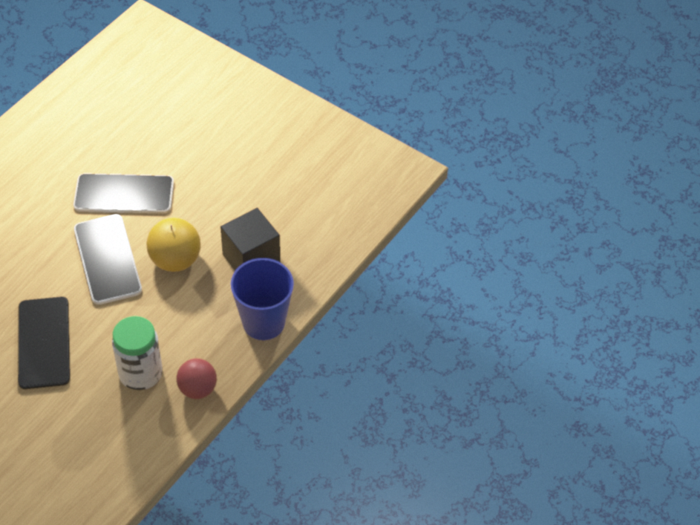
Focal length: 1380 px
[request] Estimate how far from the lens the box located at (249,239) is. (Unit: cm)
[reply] 201cm
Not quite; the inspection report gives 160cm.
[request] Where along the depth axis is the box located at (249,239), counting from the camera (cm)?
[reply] 160cm
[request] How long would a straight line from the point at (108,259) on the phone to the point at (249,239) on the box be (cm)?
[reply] 18cm
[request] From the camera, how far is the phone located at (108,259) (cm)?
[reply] 164cm
